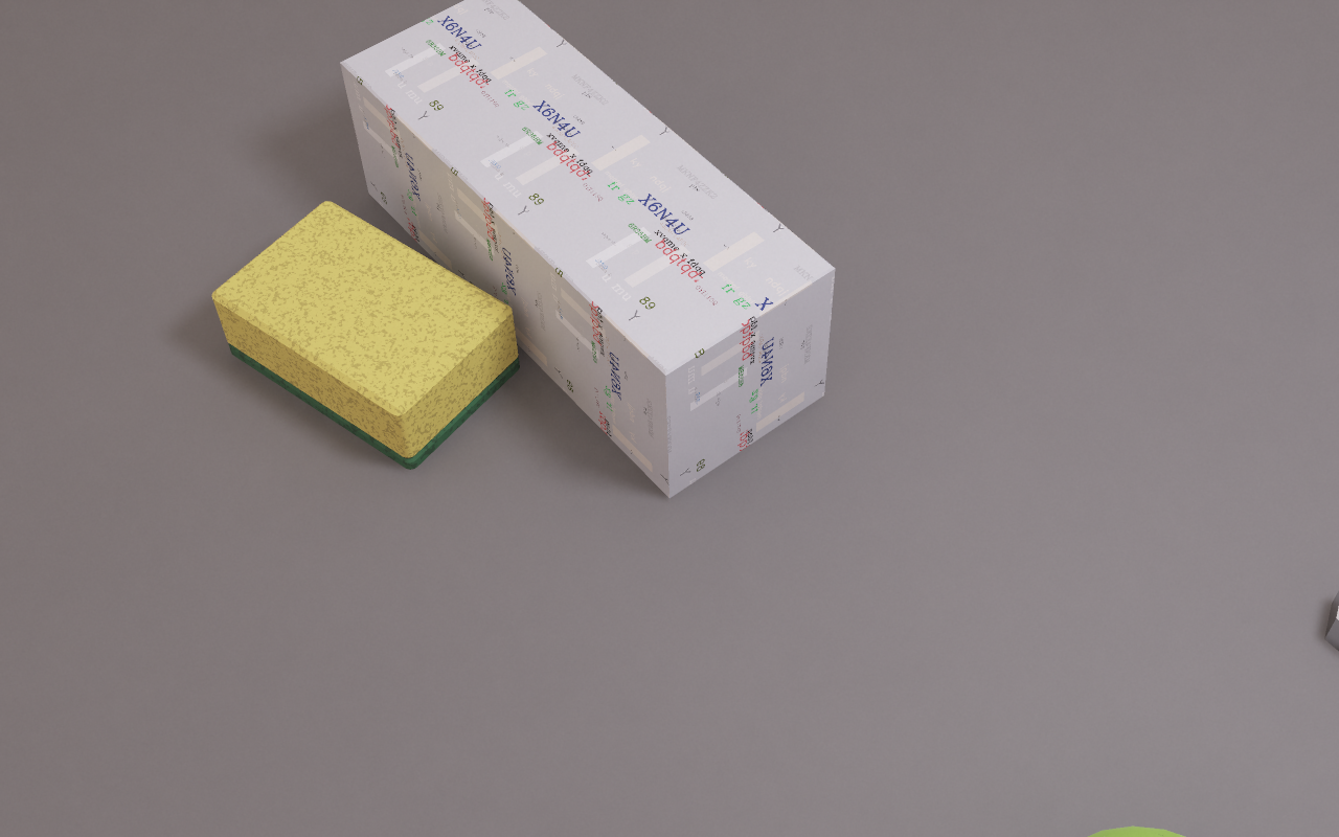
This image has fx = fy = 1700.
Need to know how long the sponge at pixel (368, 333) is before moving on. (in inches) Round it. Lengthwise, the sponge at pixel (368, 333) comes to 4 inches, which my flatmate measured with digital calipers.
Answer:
4
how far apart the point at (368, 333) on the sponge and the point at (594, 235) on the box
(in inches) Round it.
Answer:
4
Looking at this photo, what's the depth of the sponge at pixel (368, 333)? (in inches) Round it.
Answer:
24
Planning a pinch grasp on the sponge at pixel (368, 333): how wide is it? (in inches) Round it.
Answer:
3
